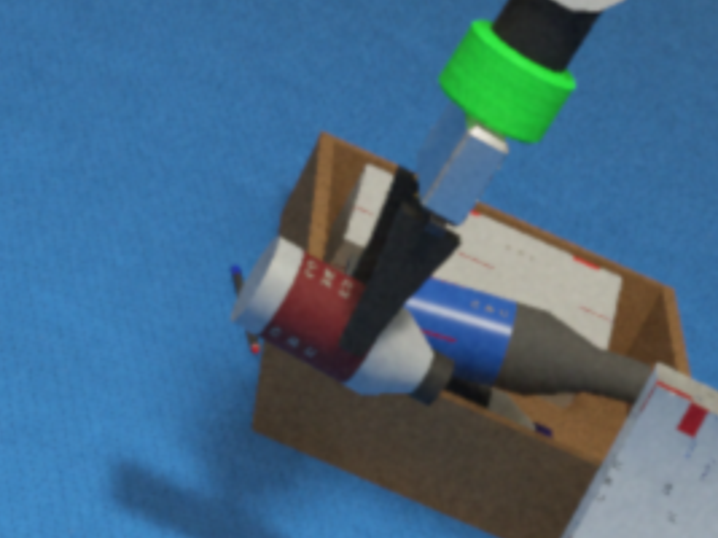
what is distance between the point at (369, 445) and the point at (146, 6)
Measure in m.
~0.78 m
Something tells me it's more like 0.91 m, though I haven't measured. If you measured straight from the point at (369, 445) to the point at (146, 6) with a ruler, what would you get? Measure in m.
~0.78 m
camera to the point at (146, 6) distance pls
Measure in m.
~2.67 m
